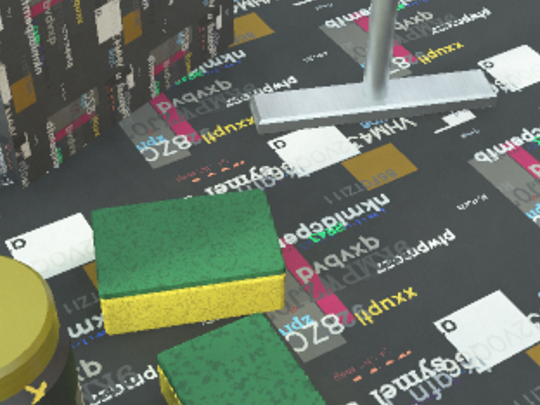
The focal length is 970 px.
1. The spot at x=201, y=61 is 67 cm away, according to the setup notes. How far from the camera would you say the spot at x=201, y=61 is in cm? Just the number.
67
